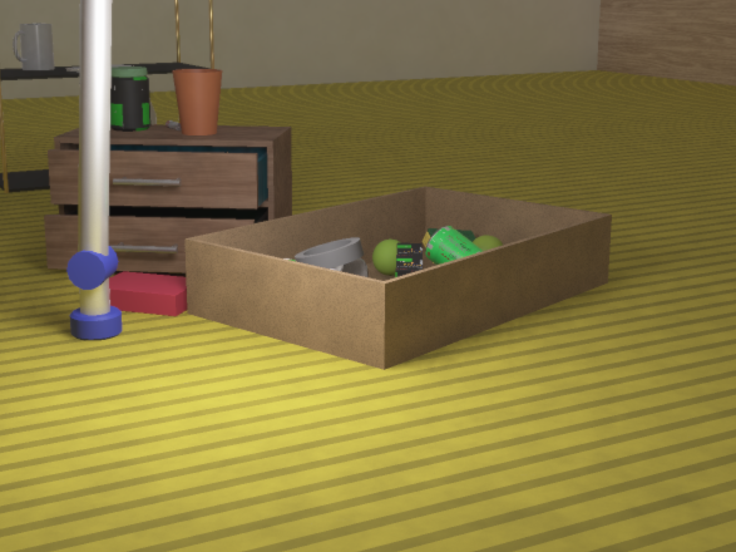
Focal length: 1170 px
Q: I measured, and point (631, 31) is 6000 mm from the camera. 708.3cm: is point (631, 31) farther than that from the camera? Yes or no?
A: no
